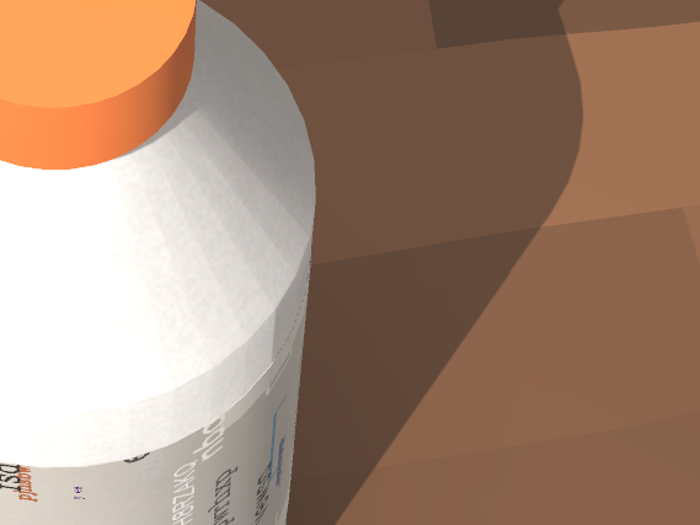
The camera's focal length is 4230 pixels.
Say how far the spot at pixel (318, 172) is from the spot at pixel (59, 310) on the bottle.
The spot at pixel (59, 310) on the bottle and the spot at pixel (318, 172) are 5.4 inches apart.
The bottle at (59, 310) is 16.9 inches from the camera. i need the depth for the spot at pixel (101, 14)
The z-distance from the camera to the spot at pixel (101, 14) is 16.3 inches.
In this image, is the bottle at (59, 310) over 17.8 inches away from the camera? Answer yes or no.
No
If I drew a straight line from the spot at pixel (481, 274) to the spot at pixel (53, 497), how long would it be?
The Euclidean distance from the spot at pixel (481, 274) to the spot at pixel (53, 497) measures 4.3 inches.
